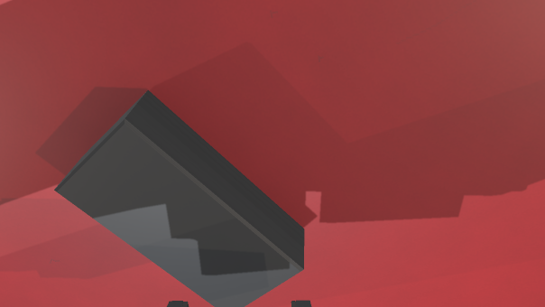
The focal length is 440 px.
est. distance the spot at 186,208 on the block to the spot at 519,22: 11 cm
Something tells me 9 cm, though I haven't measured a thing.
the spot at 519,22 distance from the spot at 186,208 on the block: 11 cm
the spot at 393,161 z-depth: 15 cm
